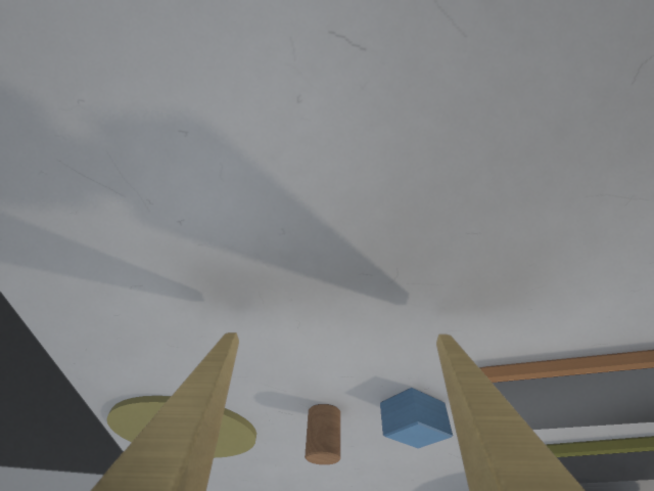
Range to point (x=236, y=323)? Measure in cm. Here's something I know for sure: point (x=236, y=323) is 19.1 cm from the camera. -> 19.1 cm
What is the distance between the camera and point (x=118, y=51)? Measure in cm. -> About 10 cm
